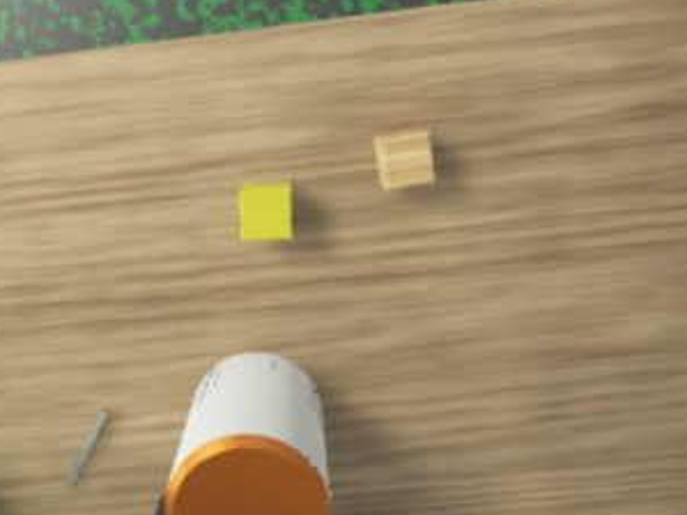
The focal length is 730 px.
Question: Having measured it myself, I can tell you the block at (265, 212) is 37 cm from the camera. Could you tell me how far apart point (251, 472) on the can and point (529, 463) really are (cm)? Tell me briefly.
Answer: Straight line: 20 cm.

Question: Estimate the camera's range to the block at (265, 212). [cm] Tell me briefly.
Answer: According to the information above, 37 cm.

